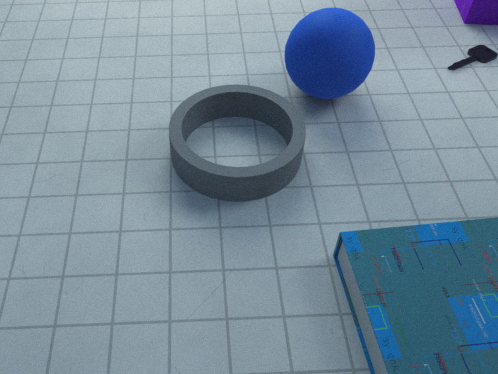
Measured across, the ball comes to 0.064 m.
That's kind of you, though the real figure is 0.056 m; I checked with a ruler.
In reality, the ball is 0.056 m wide.
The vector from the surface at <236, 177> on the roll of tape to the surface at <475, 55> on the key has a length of 0.232 m.
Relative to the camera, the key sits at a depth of 0.39 m.
